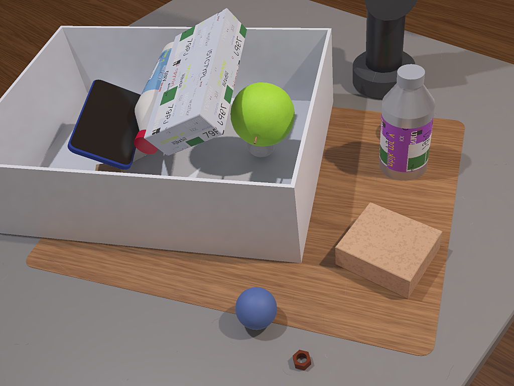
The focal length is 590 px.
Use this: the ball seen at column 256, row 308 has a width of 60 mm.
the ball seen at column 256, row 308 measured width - 60 mm
